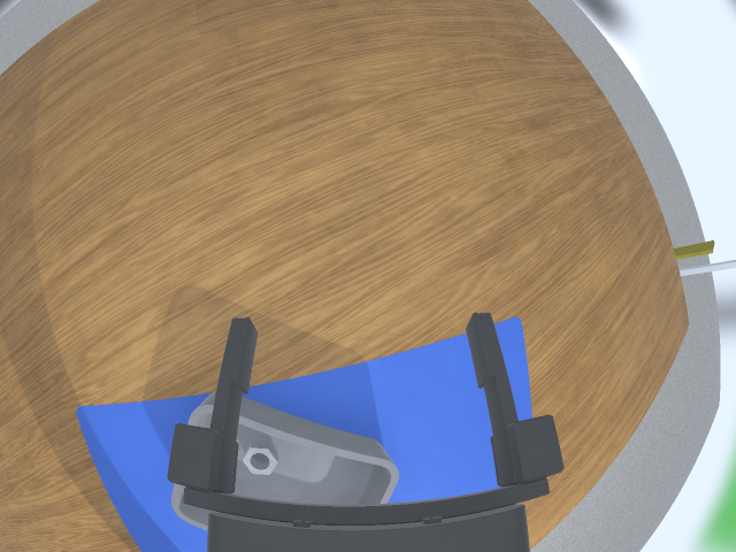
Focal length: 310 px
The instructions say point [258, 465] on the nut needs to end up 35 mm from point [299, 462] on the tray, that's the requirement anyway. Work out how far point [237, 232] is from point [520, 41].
531 mm
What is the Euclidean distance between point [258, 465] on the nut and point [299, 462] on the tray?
36 mm
